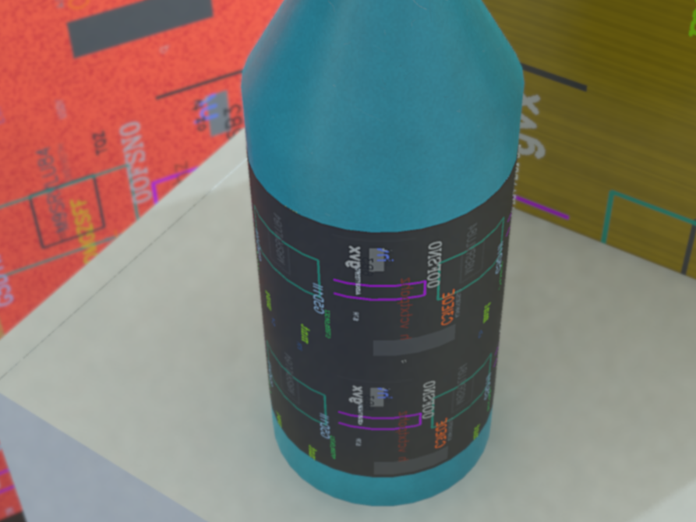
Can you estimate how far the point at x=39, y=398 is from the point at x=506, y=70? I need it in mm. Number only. 199
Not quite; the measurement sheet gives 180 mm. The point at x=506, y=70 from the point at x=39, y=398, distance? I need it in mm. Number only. 180
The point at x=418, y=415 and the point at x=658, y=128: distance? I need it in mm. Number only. 118
